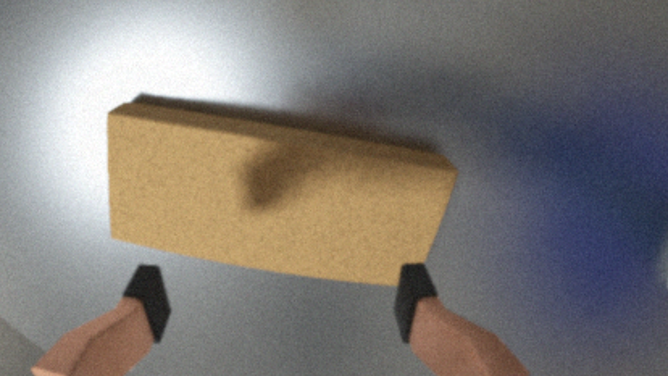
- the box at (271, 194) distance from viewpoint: 0.179 m
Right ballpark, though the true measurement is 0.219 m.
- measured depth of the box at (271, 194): 0.219 m
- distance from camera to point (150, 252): 0.266 m
